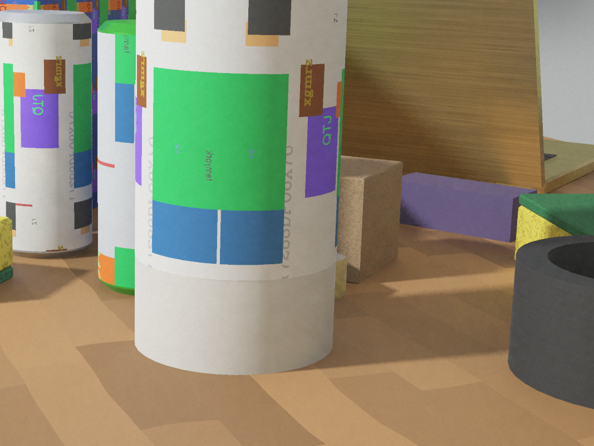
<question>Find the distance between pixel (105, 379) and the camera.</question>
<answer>470 millimetres</answer>
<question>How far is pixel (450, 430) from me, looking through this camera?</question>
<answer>431 millimetres</answer>
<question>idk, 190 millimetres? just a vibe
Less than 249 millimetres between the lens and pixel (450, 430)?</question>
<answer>no</answer>
